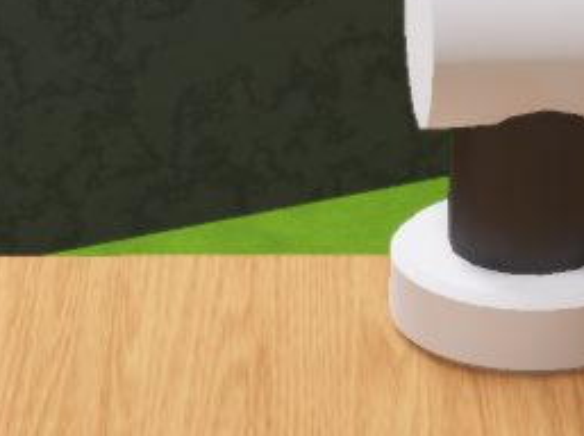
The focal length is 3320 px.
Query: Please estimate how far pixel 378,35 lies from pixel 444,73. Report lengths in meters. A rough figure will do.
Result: 2.5
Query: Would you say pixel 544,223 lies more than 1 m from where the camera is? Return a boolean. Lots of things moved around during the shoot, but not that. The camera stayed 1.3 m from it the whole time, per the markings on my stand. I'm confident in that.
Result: True
